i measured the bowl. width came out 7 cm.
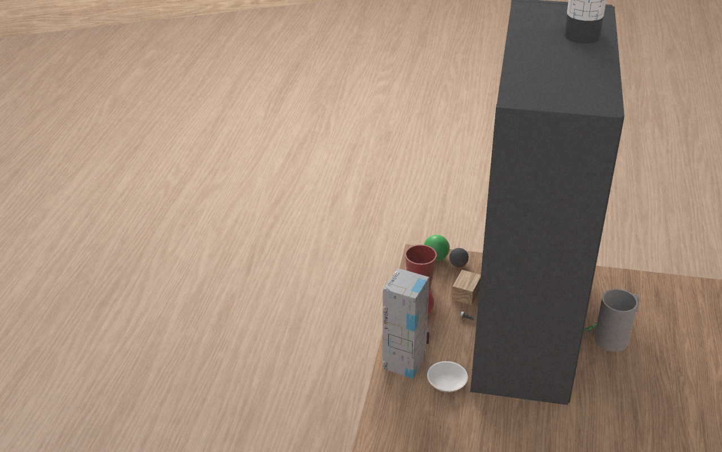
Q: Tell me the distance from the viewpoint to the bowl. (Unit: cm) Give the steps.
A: Real span ~ 7.0 cm (given)
Edge pixels: (427, 376), (467, 376)
Apparent span = 467 - 427 = 40 px
Focal length ~ 880 px
Depth = focal length * real span / apparent span = 880 * 7.0 / 40 = 154.0 cm
